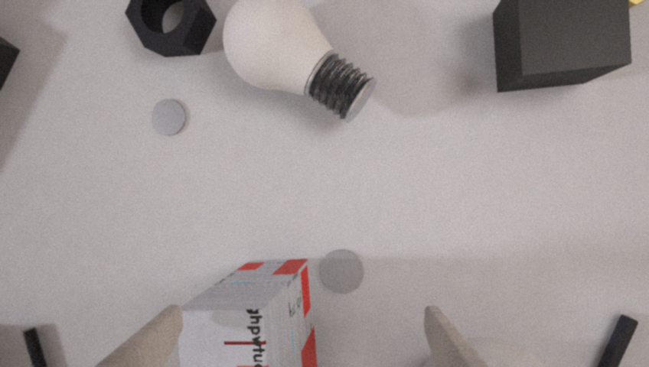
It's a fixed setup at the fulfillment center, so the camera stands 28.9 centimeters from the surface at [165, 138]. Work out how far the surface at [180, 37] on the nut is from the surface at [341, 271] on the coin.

18.7 centimeters

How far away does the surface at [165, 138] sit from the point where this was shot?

28.9 centimeters

